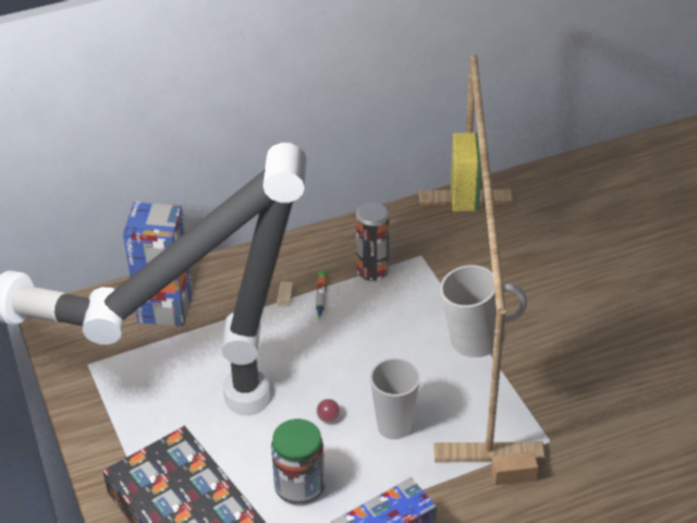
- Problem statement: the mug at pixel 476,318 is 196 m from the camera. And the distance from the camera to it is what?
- 196 m can't be right. It looks like about 196 centimetres.
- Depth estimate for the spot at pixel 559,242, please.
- Approximately 244 centimetres.
